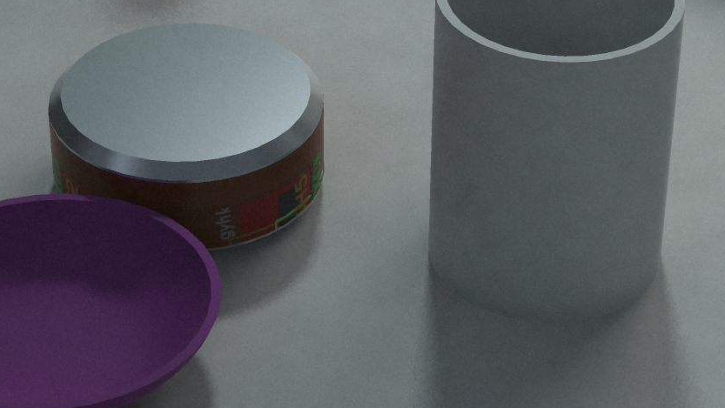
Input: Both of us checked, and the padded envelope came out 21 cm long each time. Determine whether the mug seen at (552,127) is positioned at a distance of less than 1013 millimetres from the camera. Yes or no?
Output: Yes.
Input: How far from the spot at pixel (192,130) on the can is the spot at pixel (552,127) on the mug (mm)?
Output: Around 120 millimetres.
